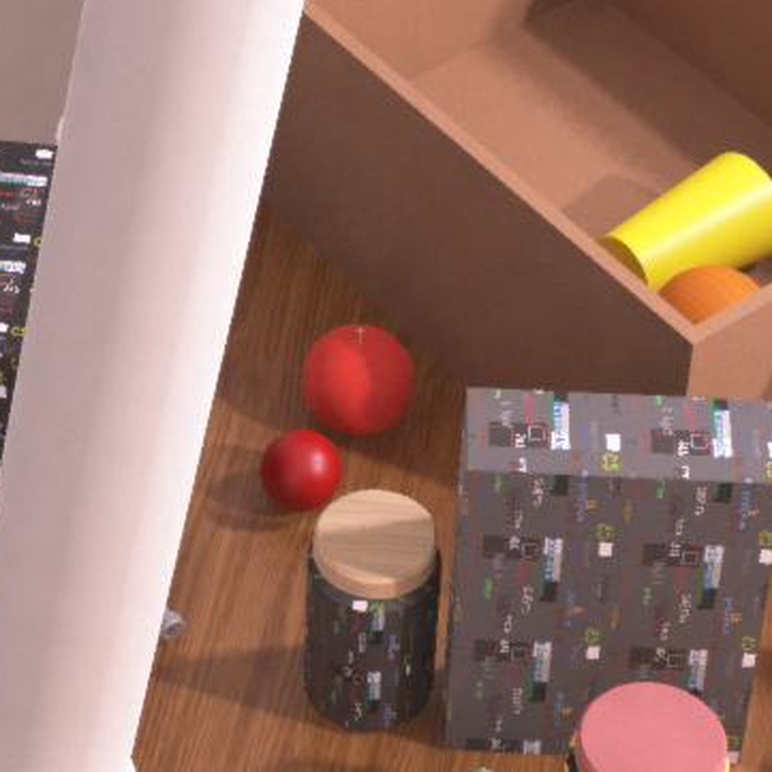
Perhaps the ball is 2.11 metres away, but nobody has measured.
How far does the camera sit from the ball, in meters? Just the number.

1.86

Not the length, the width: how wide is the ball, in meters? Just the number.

0.04

